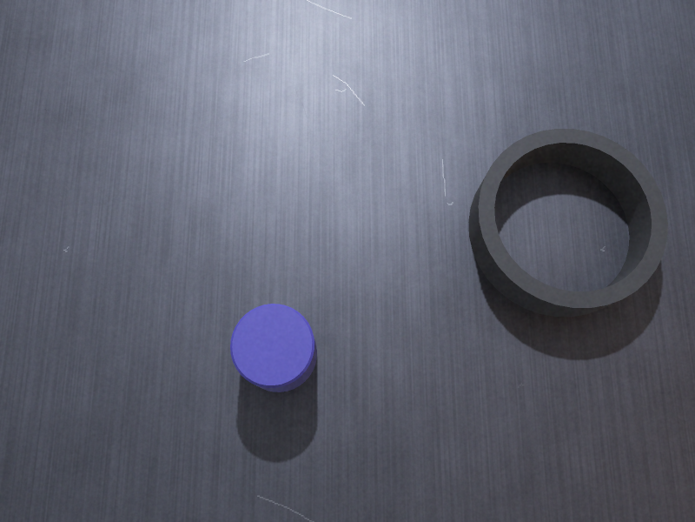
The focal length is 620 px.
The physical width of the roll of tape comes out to 3.7 inches.
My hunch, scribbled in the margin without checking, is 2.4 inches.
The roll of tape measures 3.7 inches across.
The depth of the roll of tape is 12.6 inches.
